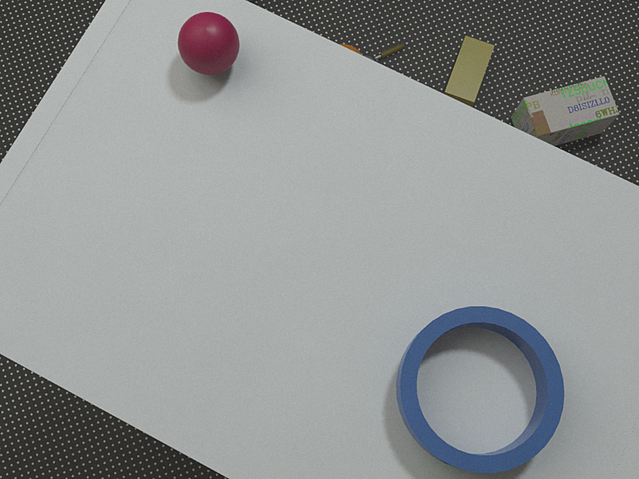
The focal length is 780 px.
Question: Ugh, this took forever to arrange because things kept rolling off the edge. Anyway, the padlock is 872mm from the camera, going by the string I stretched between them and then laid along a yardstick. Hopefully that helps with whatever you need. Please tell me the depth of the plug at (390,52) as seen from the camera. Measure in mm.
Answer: about 1209mm

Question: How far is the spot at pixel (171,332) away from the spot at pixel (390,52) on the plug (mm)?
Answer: about 832mm

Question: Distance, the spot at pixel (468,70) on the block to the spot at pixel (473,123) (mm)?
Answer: about 702mm

